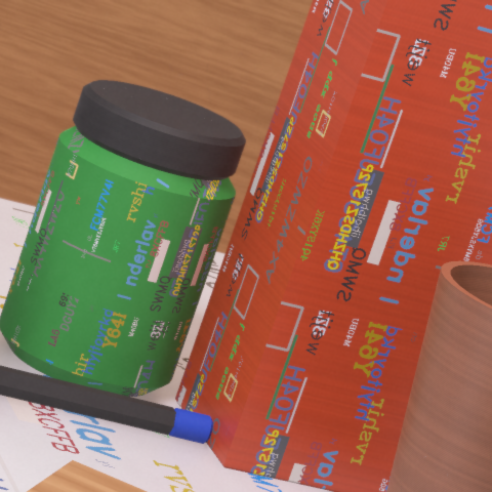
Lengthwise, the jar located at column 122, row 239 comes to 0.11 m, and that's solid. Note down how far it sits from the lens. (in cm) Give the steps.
Physical size = 11.0 cm (given)
Edge pixels: (76, 383), (170, 94)
Apparent size = √((170 - 76)² + (383 - 94)²) = 304 px
Focal length ≈ 3000 px
Distance from the camera = focal length · physical size / apparent size = 3000 · 11.0 / 304 = 108.6 cm
